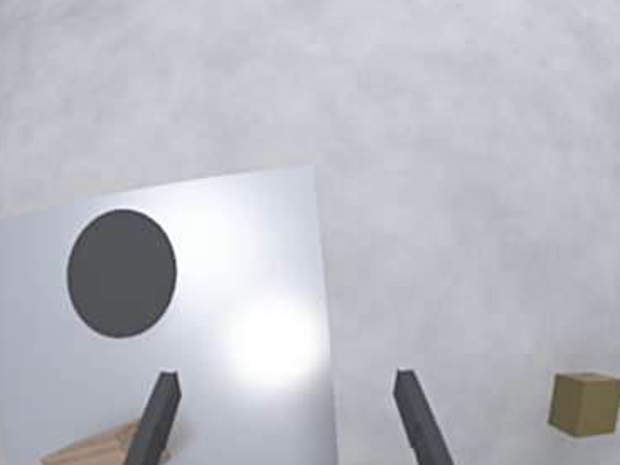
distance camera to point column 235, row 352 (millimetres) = 252
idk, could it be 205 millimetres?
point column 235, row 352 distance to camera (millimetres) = 252
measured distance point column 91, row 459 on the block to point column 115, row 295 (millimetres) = 121
